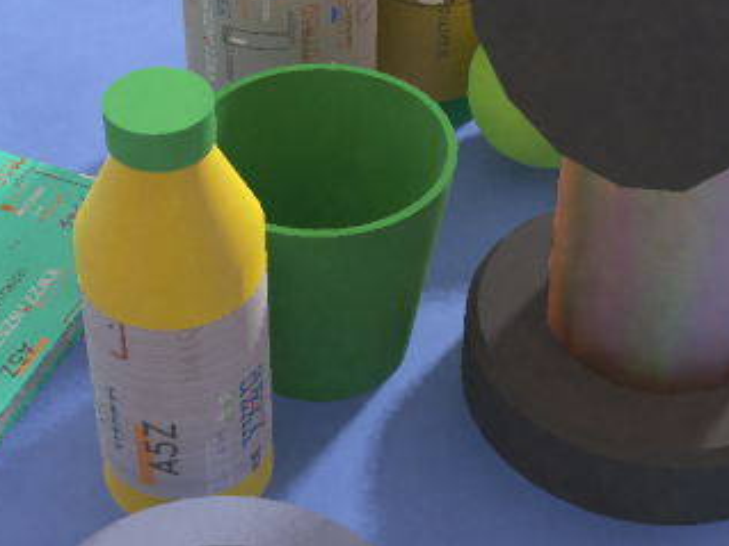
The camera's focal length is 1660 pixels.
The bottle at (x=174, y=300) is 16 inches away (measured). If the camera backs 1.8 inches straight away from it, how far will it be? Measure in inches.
17.8 inches

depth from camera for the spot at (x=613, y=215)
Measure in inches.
17 inches

